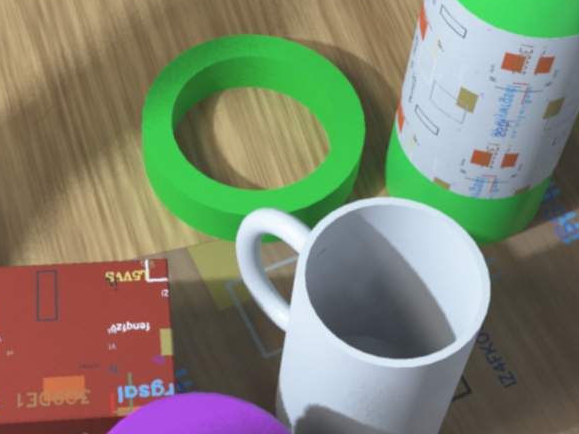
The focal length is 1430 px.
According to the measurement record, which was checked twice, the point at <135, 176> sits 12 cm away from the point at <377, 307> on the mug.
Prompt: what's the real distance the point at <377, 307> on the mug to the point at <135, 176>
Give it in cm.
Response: 12 cm.

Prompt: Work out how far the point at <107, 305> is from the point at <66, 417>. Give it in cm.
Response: 4.2 cm.

